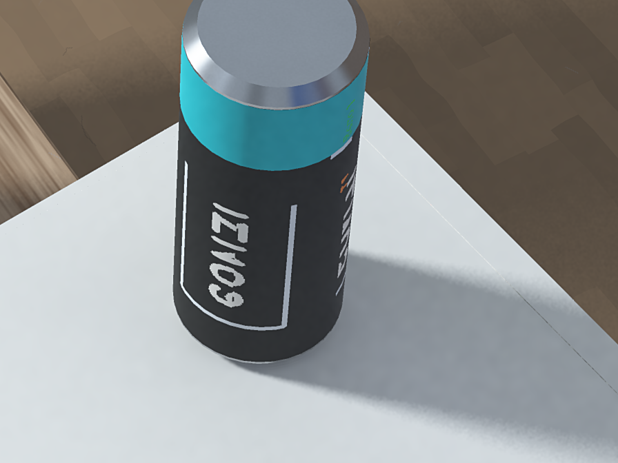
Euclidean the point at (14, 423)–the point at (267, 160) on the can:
13 cm
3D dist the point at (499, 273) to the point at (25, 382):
15.4 cm
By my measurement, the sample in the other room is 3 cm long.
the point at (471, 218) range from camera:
109.1 cm
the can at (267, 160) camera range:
96.7 cm
